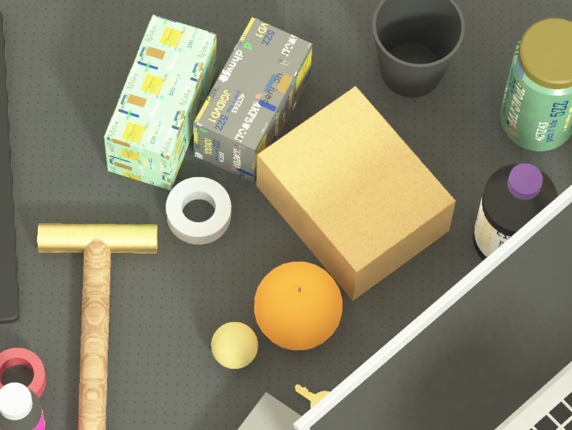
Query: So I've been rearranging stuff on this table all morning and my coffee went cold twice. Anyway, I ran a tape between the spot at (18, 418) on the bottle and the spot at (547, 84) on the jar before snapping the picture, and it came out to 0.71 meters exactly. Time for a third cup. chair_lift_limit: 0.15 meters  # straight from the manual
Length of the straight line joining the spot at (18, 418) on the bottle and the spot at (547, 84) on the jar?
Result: I get 0.71 meters.
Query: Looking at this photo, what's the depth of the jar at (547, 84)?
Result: That's 2.7 meters.
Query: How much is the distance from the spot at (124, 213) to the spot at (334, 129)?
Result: Straight line: 0.27 meters.
